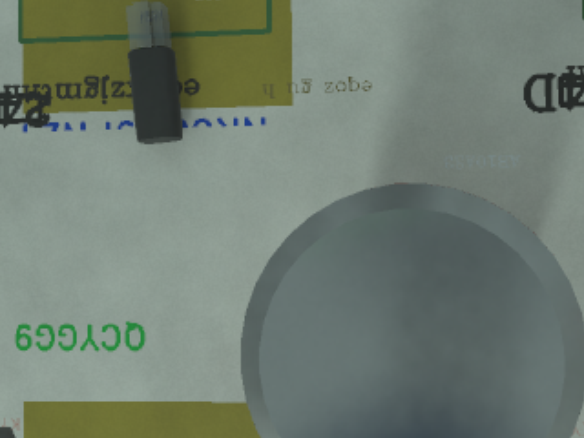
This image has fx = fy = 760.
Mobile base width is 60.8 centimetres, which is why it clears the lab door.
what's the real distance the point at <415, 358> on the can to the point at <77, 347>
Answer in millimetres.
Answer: 181mm.
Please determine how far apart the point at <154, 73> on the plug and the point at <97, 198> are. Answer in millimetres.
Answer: 47mm.
